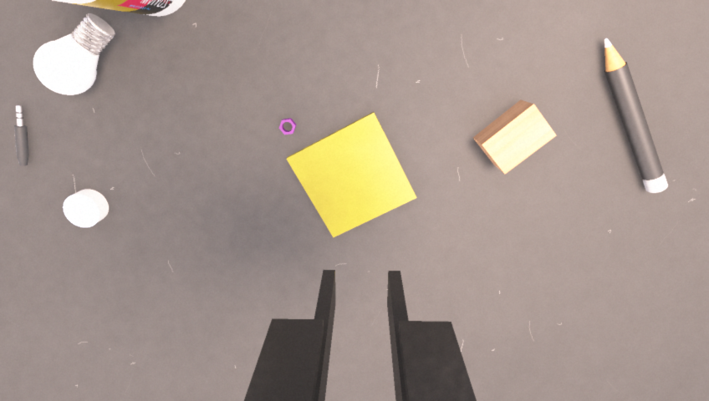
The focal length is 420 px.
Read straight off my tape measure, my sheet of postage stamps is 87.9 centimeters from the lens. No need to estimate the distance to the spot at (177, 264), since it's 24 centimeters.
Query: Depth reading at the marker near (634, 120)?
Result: 20.1 centimeters.
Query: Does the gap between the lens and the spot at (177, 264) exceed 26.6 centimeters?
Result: no
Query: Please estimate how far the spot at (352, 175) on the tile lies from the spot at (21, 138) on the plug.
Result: I get 16.8 centimeters.
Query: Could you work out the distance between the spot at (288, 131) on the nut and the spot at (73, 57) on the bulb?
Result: It comes to 9.8 centimeters.
